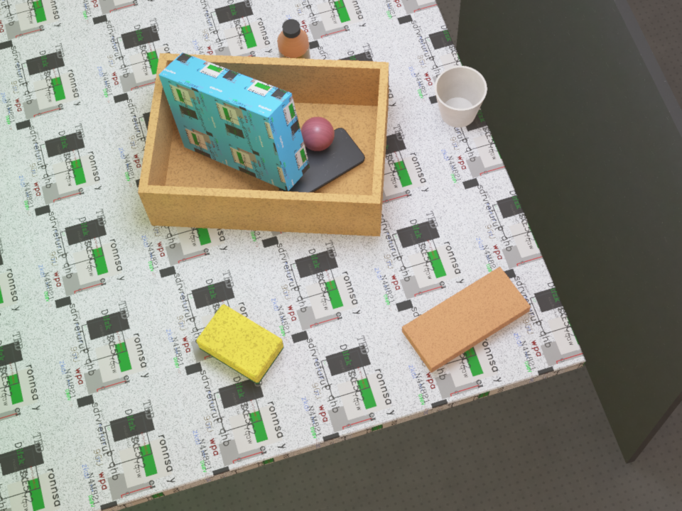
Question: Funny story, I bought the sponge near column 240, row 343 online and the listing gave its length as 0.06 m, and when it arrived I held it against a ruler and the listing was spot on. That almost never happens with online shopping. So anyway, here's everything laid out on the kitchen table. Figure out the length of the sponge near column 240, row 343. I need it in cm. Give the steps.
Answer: True span: about 6.0 cm, as given
There's nothing to calculate: the length is 6.0 cm.
